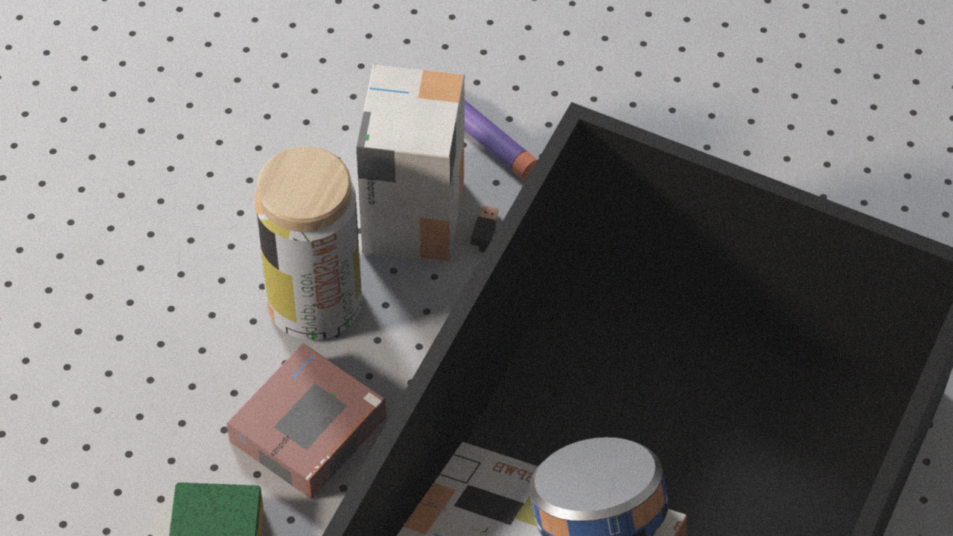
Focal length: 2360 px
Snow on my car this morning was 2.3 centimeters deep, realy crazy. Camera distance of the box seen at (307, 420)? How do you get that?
Physical span ≈ 8.7 cm
Edges: (264, 466), (348, 374)
Span in pixels = sqrt((348 - 264)^2 + (466 - 374)^2) = 125 px
Depth = focal length * physical span / span in pixels = 2360 * 8.7 / 125 = 164.3 cm
